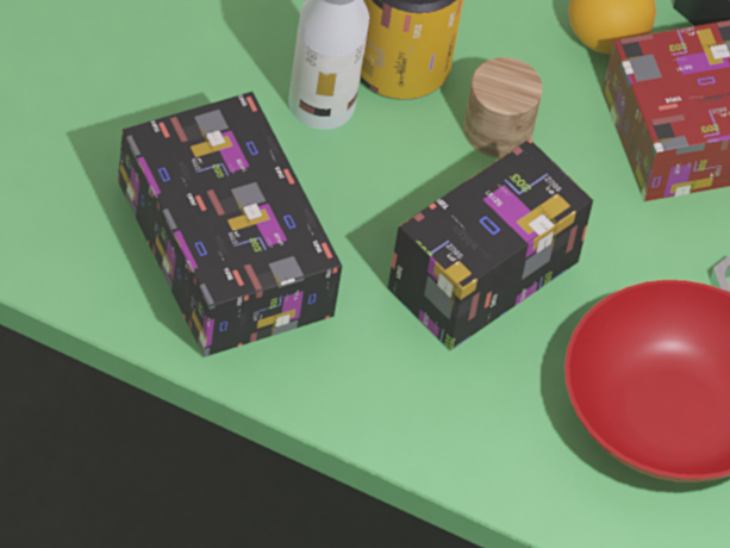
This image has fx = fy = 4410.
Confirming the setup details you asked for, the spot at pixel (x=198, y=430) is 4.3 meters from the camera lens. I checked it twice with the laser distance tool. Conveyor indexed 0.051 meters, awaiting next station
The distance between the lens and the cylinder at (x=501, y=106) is 3.6 meters.
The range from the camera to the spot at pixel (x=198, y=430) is 4.3 meters.
